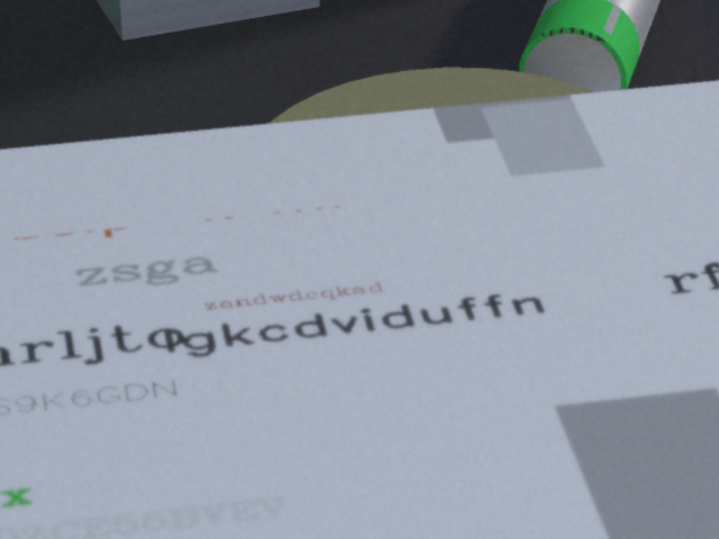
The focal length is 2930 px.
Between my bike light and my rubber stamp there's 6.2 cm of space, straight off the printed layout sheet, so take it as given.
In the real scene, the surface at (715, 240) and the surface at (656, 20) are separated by 19.7 cm, point to point.
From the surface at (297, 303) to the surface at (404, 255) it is 1.6 cm.
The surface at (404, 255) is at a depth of 33.4 cm.
